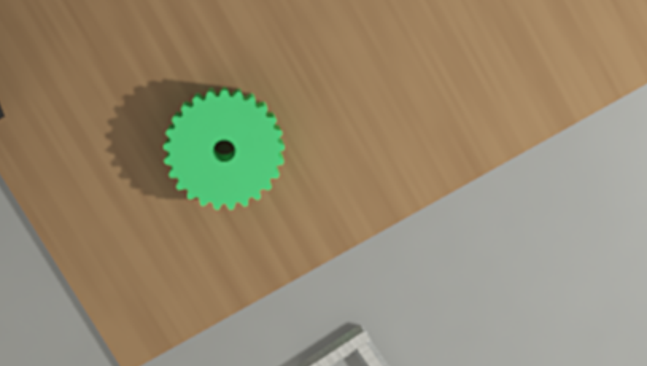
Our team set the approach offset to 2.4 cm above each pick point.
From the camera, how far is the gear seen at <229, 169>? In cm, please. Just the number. 35.1
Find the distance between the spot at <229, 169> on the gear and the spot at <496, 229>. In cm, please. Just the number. 11.4
